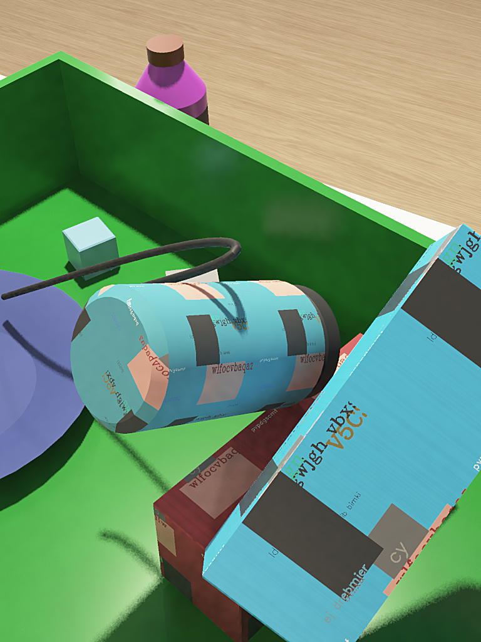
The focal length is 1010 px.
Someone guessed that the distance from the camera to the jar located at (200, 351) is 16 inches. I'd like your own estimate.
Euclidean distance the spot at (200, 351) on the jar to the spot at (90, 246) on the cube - 13 inches
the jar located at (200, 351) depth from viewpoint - 19 inches
